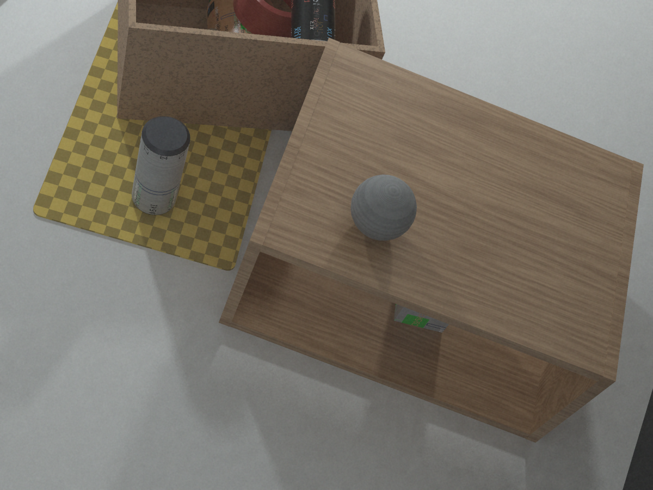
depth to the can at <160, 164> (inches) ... 43.7
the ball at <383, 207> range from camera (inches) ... 38.8
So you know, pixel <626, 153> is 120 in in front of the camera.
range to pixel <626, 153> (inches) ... 120
